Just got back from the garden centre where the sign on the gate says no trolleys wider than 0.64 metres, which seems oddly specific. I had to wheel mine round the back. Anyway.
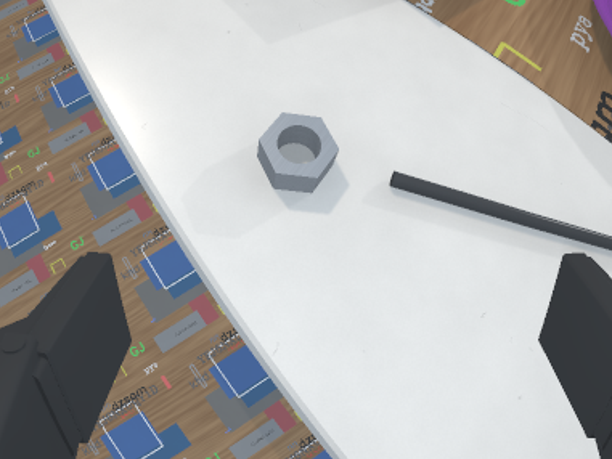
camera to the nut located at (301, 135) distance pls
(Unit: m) 0.188m
